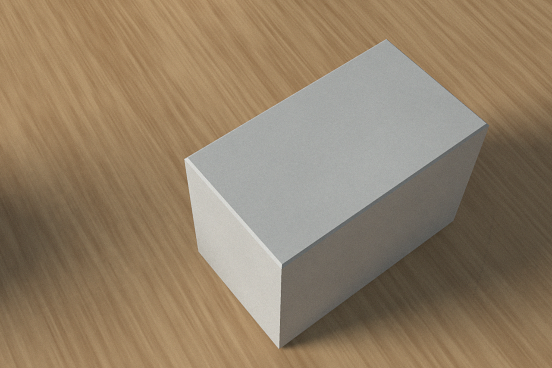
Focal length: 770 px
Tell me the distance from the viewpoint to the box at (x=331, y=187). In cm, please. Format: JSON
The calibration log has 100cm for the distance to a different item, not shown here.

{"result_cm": 22.5}

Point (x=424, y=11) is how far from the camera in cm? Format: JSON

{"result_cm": 34.9}

